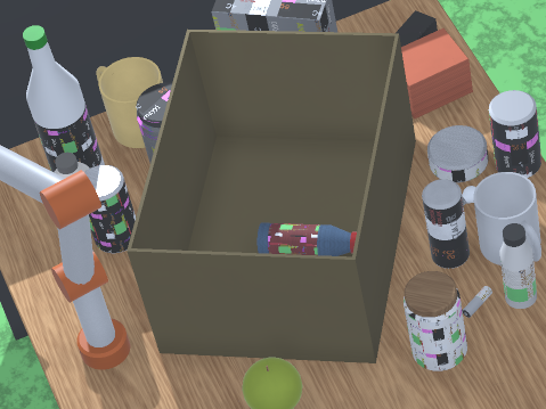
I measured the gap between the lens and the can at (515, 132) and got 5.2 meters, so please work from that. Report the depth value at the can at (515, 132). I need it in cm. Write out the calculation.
Depth ≈ 520.0 cm (your figure)
Answer: 520.0 cm
